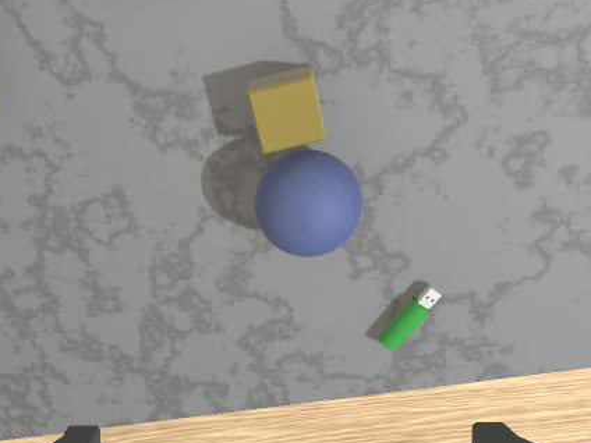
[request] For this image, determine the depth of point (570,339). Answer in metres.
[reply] I'd say 0.419 m.
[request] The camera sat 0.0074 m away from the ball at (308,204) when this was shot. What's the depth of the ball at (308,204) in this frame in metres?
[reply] I think there's been a mix-up: it looks like 0.327 m, not 0.0074 m.
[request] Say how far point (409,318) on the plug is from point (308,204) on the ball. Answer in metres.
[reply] I get 0.115 m.
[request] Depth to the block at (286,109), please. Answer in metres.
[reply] That's 0.332 m.
